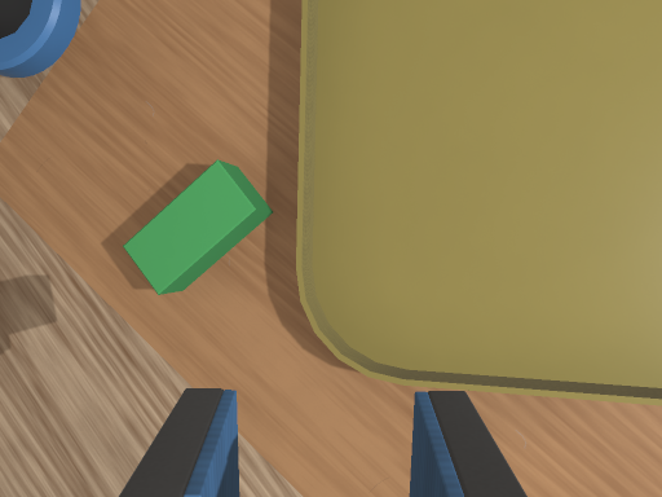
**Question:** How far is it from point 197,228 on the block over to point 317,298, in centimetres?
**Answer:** around 7.7 cm

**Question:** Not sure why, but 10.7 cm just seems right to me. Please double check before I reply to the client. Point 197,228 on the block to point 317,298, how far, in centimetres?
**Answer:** around 7.7 cm

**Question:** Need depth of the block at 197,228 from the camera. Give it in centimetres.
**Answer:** around 30.6 cm

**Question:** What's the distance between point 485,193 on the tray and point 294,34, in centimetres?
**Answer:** around 14.3 cm

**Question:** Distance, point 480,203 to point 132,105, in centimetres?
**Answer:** around 21.8 cm

